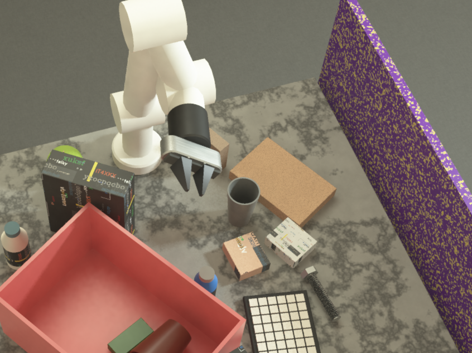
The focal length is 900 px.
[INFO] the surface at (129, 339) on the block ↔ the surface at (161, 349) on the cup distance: 9 centimeters
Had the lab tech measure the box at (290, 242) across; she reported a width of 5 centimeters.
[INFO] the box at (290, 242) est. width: 5 centimeters
